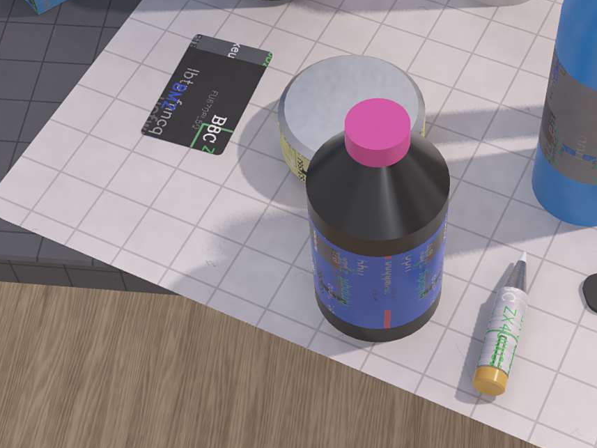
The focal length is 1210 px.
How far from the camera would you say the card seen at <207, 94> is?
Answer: Approximately 74.9 cm.
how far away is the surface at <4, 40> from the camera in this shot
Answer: Looks like 78.6 cm.
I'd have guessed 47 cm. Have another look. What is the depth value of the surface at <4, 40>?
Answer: Depth: 78.6 cm.
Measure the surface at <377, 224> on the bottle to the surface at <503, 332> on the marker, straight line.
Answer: The distance is about 11 cm.
